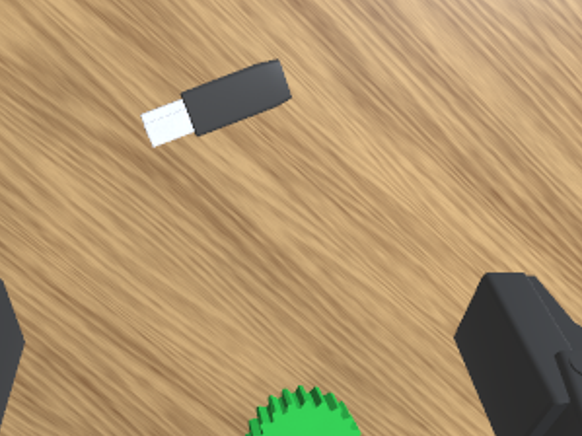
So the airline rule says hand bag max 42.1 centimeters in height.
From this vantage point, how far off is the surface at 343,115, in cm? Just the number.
19.7
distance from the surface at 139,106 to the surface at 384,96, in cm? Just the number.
8.8
